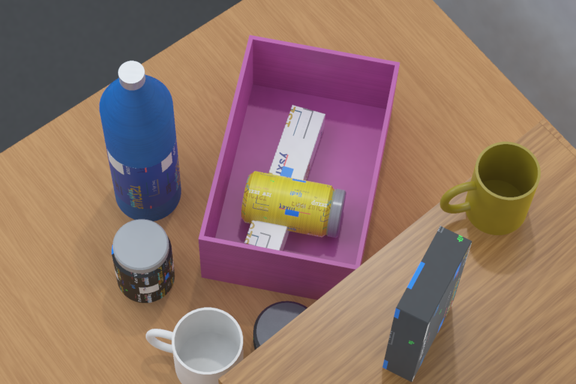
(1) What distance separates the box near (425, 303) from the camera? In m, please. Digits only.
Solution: 1.47
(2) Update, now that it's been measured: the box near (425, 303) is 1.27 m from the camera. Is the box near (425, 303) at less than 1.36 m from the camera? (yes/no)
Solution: Yes
